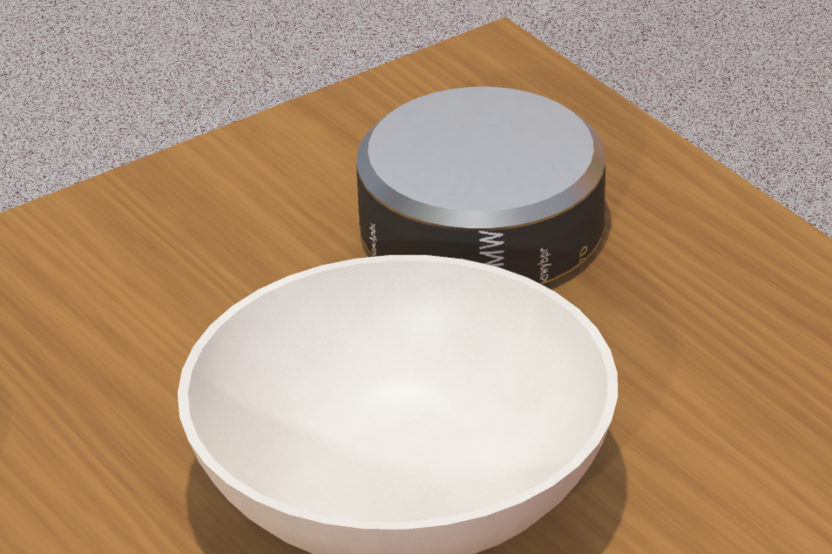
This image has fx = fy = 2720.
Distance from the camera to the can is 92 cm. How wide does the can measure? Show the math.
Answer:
Depth ≈ 92.0 cm (given)
Edge pixels: (357, 158), (603, 200)
Size in the image = sqrt((603 - 357)^2 + (200 - 158)^2) = 250 px
True size = depth * size in the image / focal length = 92.0 * 250 / 2720 = 8.5 cm
